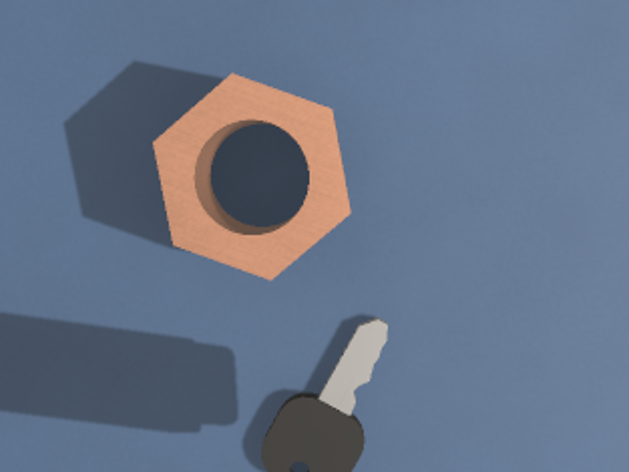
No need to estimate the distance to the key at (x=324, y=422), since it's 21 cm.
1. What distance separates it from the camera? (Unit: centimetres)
21 cm
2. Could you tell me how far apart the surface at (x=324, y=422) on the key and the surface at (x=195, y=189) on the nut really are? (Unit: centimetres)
7.1 cm
